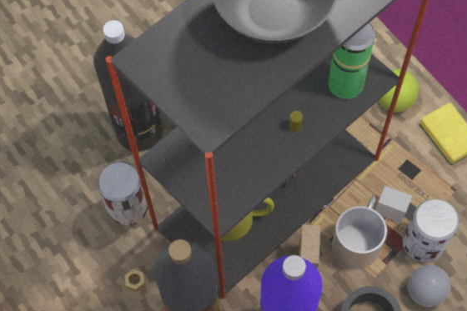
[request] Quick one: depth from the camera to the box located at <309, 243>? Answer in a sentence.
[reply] It's about 1.36 m away.
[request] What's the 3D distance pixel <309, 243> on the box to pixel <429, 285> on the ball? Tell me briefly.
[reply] Roughly 0.21 m in a straight line.
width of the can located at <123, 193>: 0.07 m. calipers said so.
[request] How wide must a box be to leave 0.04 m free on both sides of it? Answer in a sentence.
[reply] It works out to 0.15 m.
